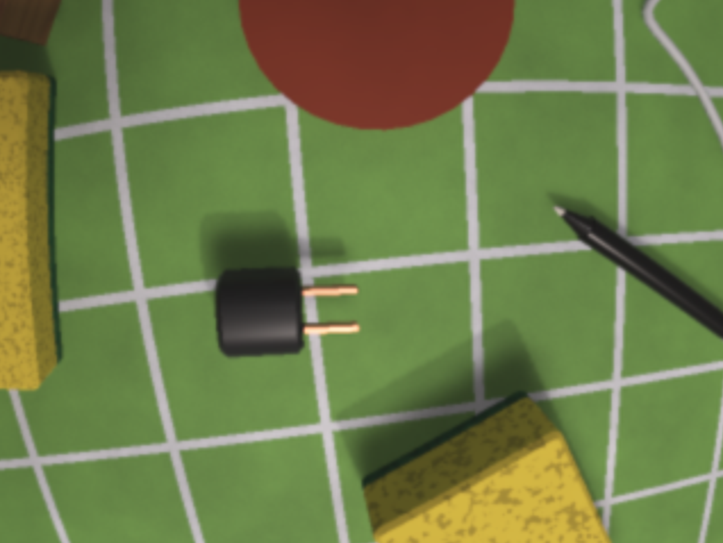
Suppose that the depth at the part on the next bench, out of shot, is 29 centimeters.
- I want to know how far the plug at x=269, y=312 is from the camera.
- 19.3 centimeters
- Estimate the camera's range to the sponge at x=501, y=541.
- 20.9 centimeters
